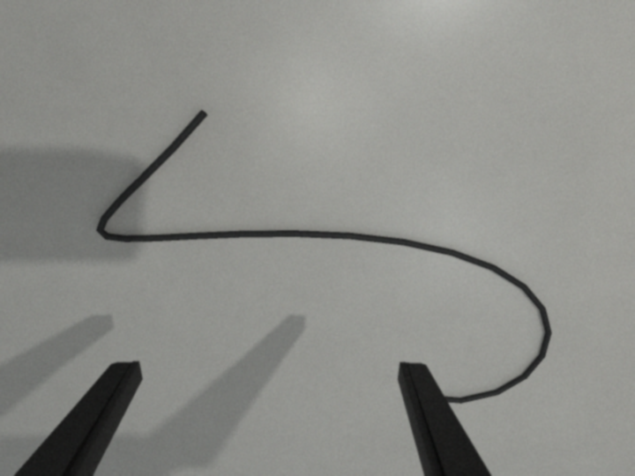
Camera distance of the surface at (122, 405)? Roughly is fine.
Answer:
0.11 m
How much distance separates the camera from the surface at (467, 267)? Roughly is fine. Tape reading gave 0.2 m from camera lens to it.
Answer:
0.2 m
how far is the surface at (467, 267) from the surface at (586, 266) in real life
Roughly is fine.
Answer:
0.06 m
